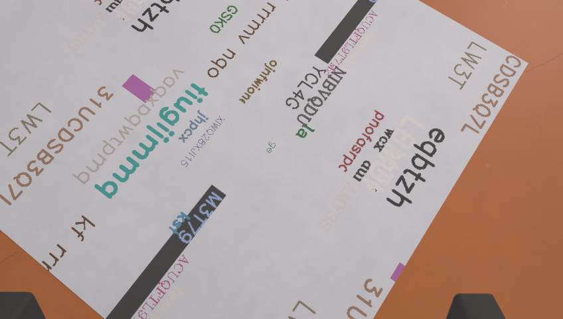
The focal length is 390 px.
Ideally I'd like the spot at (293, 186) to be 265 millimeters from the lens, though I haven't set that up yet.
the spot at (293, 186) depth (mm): 176
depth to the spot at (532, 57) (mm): 196
